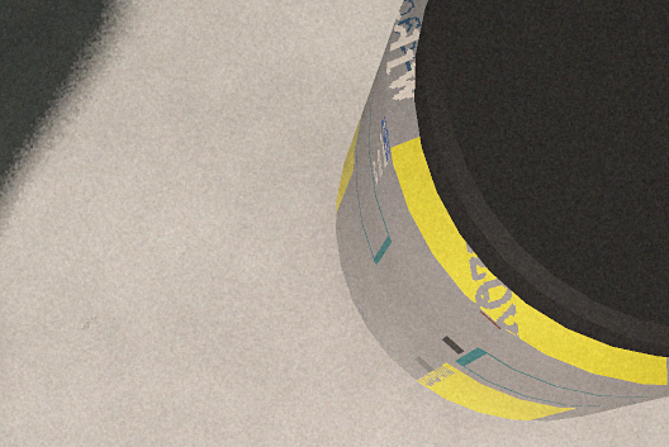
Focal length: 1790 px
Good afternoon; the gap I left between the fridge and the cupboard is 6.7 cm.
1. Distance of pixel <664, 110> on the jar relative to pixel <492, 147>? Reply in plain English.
About 2 cm, straight-line.
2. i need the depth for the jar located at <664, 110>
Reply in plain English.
Its depth is about 21.1 cm.
